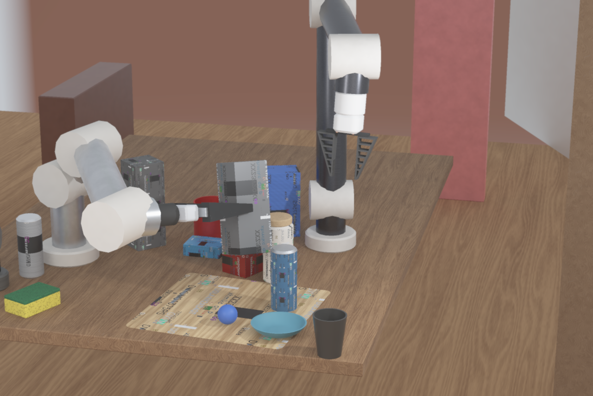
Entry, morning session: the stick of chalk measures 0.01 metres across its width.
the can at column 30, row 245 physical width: 0.05 metres.
